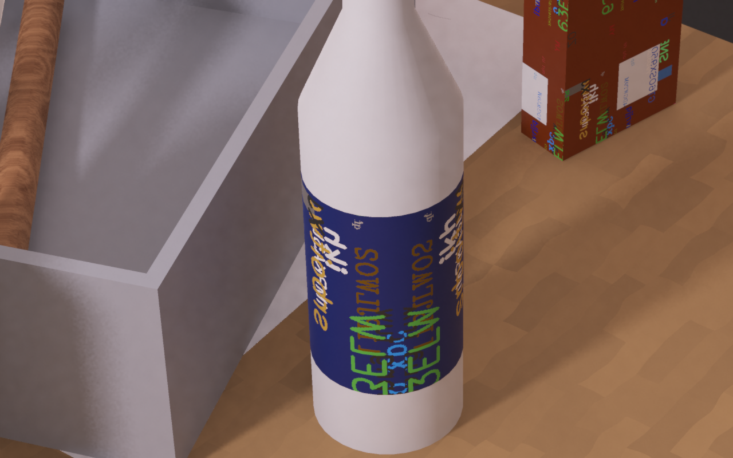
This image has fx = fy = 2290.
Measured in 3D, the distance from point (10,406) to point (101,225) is 171 mm.
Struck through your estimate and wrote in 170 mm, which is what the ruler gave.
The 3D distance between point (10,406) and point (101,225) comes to 170 mm.
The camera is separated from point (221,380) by 1158 mm.
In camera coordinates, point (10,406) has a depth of 1125 mm.
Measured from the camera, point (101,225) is 1267 mm away.
